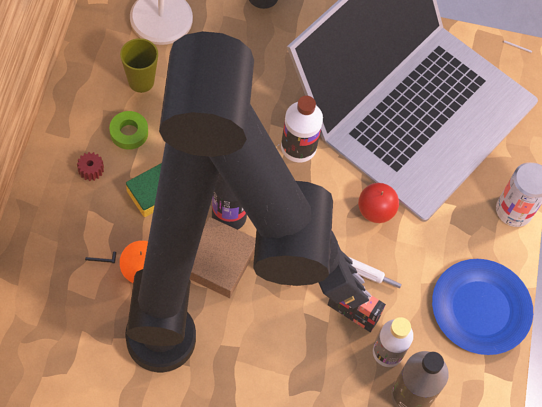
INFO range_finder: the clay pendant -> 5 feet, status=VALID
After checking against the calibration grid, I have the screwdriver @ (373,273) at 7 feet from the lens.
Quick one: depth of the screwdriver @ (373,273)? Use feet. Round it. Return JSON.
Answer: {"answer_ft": 7}
